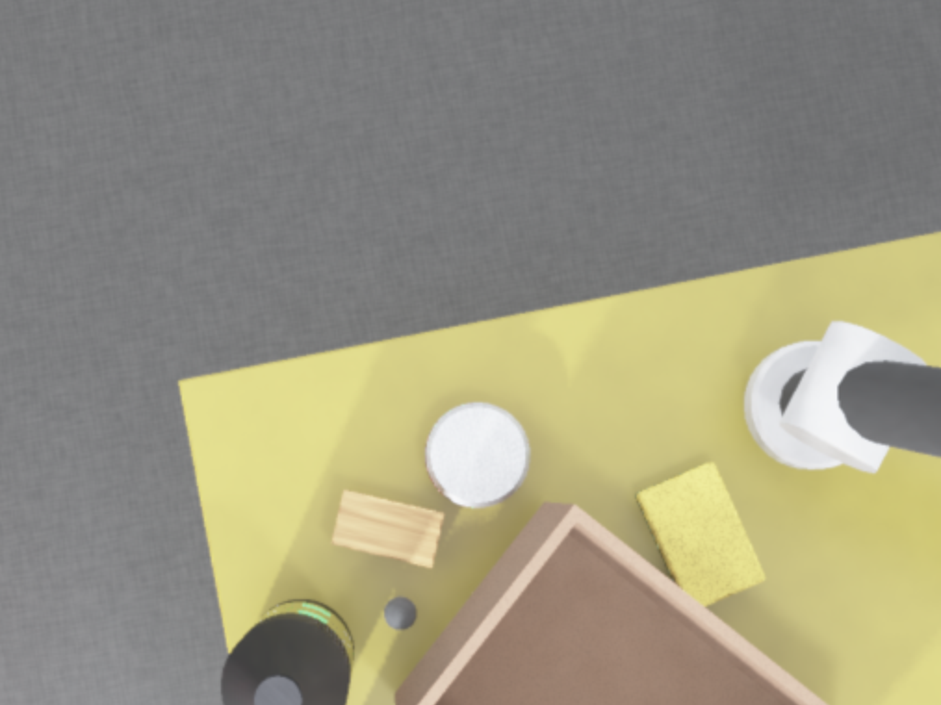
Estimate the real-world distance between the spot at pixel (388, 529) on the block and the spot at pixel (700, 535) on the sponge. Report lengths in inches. About 10 inches
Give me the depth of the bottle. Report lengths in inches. About 42.7 inches
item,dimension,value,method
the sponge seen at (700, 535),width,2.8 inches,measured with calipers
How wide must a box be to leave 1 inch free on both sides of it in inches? 4.8 inches
